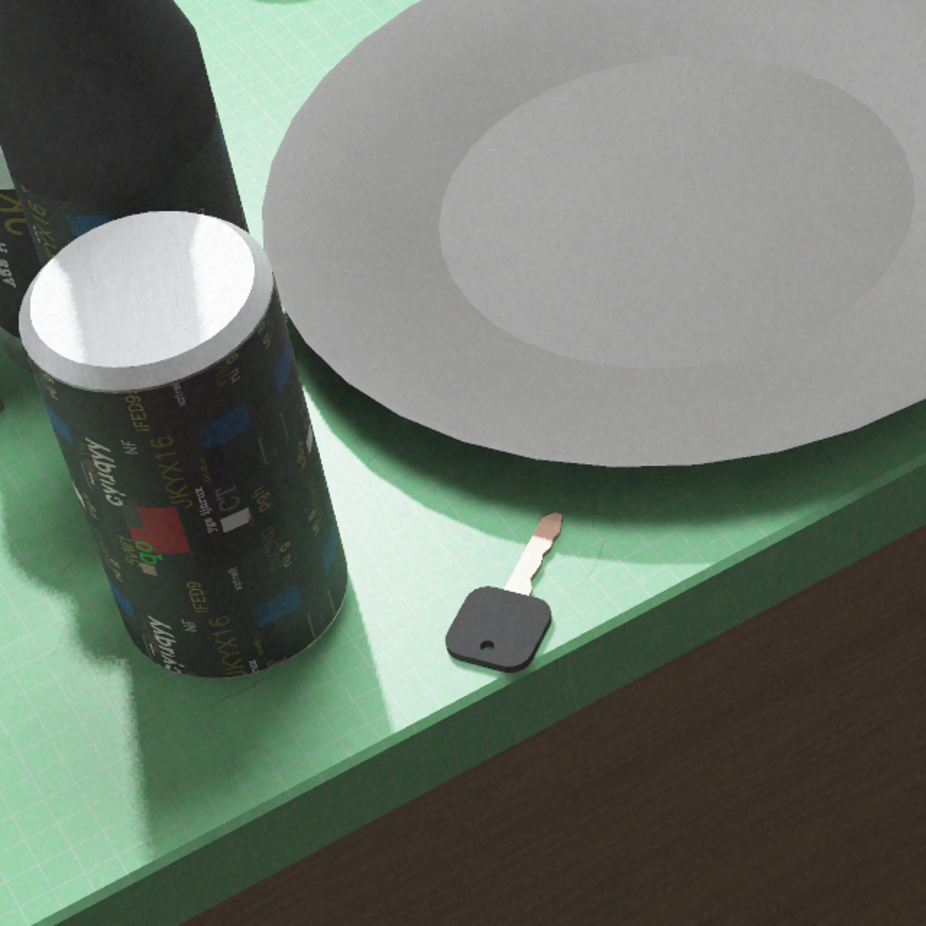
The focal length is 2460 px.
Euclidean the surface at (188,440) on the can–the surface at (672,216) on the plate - 23.3 centimeters.
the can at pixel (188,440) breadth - 6.4 centimeters.
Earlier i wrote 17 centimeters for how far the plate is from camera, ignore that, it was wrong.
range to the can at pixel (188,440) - 61.6 centimeters.
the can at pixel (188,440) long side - 13.2 centimeters.
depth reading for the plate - 78.6 centimeters.
